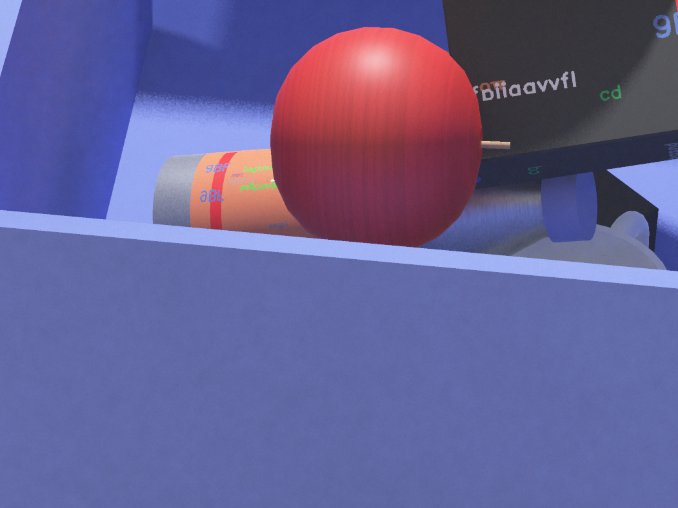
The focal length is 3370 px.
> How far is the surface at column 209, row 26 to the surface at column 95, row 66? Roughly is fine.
15 cm
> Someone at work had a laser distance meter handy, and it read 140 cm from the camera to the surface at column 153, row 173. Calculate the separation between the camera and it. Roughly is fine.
140 cm
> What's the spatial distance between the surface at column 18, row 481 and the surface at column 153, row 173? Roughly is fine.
27 cm
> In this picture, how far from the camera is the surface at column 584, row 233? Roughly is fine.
121 cm
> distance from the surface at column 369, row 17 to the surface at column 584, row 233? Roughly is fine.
28 cm
